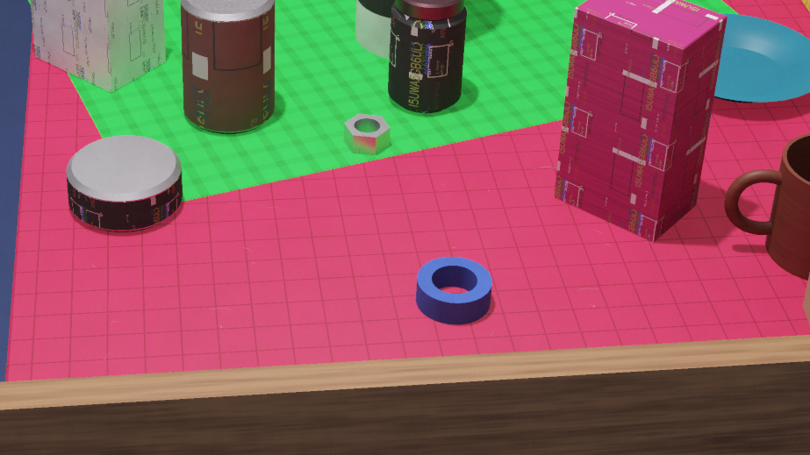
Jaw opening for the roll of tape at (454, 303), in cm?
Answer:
5.1 centimeters.
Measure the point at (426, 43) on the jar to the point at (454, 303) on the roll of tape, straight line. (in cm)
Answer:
27 centimeters.
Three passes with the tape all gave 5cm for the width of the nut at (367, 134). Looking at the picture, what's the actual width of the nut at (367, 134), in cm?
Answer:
5 centimeters.
